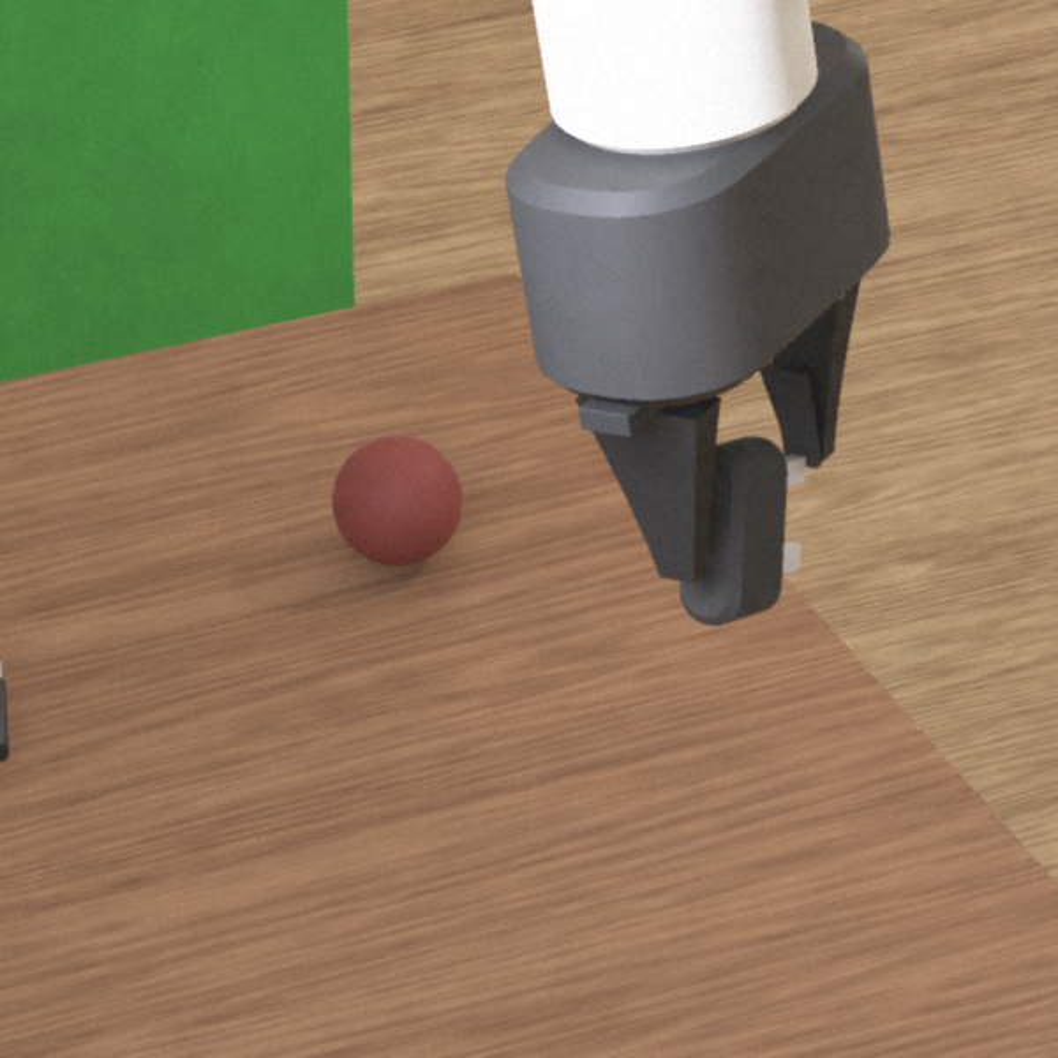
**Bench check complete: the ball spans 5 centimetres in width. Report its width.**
5 centimetres

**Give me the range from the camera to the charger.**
133 centimetres

